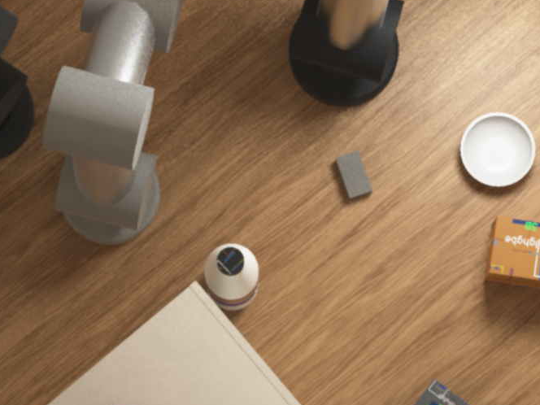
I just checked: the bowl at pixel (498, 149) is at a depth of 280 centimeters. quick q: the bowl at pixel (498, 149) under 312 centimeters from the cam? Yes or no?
yes
